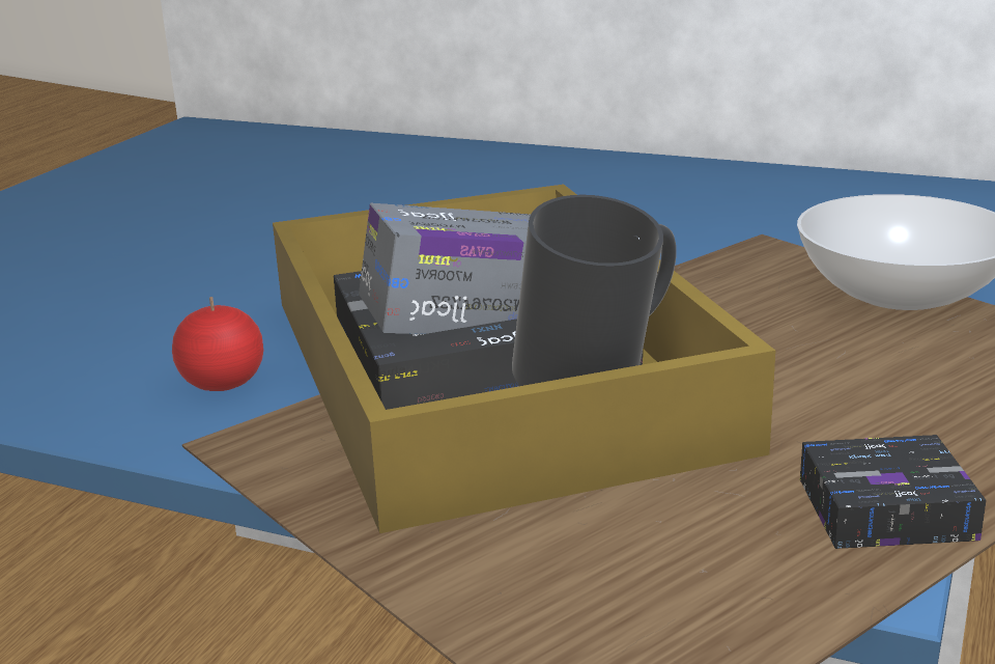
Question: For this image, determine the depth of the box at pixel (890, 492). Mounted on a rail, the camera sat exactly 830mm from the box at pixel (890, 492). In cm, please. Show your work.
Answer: Depth = 83.0 cm (given)
No estimate is needed, so the answer is 83.0 cm.
